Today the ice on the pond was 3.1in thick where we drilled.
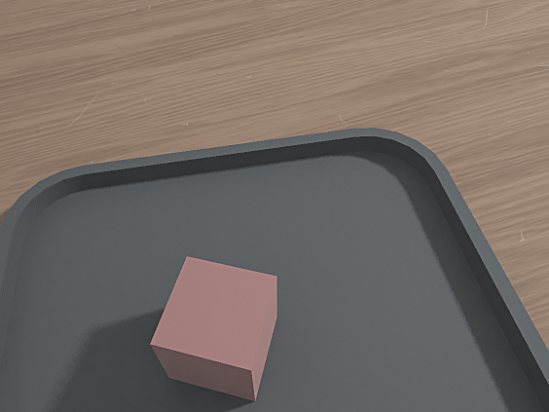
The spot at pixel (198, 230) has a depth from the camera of 8.9in.
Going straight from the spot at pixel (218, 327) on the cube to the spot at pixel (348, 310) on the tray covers 2.6in.
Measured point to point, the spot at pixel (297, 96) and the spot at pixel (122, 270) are 6in apart.
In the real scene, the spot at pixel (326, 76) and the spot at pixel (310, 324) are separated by 6.8in, point to point.
